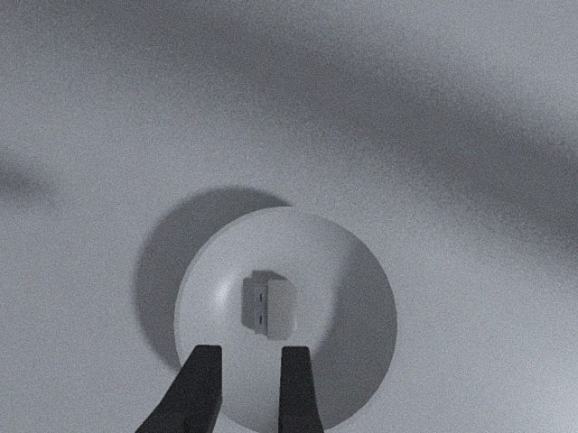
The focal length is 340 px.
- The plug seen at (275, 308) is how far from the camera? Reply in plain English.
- The depth at the plug seen at (275, 308) is 21.2 cm.
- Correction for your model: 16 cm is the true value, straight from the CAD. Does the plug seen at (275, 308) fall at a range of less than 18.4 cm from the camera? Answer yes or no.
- Yes
